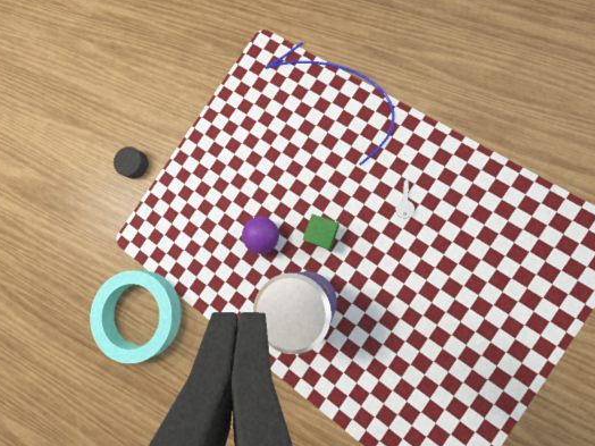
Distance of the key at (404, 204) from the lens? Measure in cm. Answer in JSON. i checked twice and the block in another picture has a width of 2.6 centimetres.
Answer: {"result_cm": 42.5}
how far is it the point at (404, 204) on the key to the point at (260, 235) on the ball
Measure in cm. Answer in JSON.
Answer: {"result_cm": 16.4}
